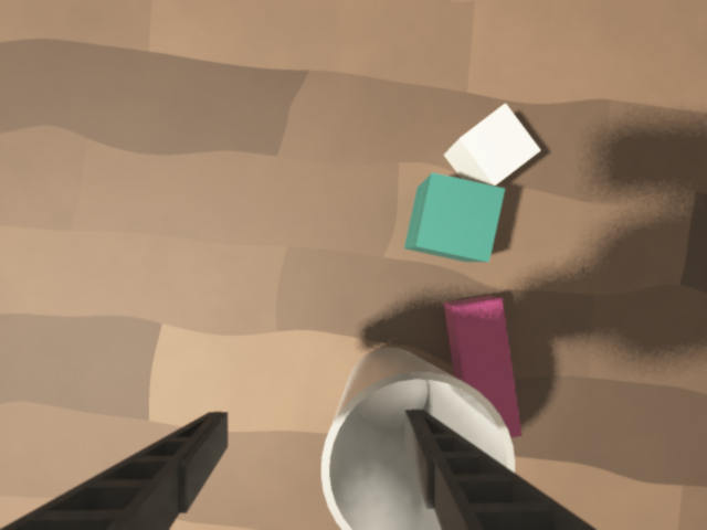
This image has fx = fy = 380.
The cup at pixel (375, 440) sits 22 cm from the camera.
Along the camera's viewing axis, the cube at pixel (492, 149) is 21 cm out.
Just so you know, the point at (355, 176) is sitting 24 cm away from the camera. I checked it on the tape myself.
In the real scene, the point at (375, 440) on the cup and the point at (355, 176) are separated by 16 cm, point to point.
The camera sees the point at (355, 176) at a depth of 24 cm.
